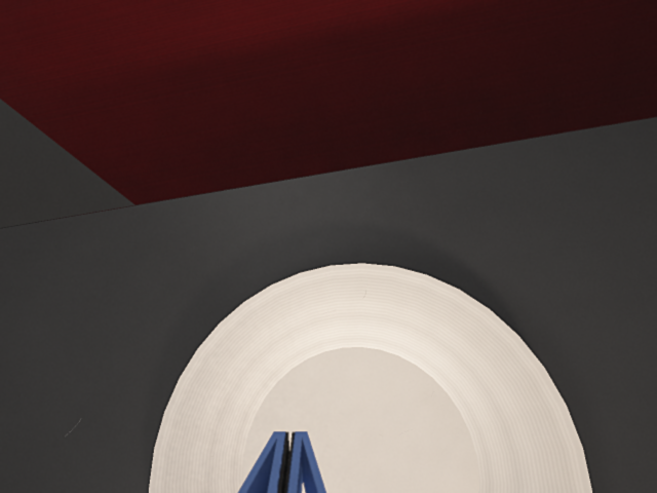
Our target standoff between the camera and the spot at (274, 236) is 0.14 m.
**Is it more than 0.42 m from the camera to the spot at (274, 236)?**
no

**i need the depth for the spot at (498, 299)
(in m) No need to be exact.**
0.26

